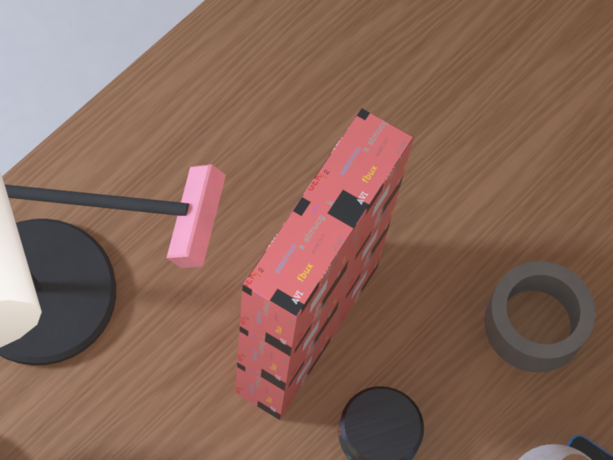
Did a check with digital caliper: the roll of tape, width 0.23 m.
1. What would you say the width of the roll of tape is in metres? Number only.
0.23
